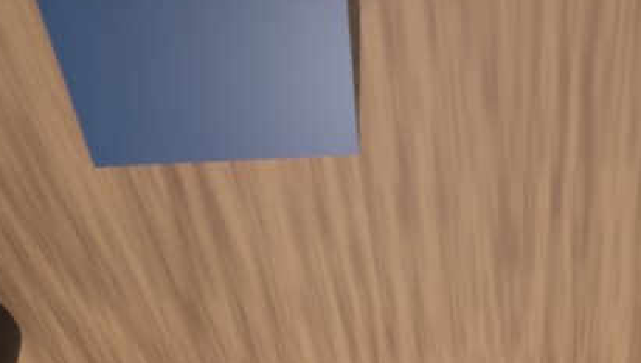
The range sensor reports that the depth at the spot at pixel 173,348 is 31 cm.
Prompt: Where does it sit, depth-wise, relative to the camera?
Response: 31 cm.

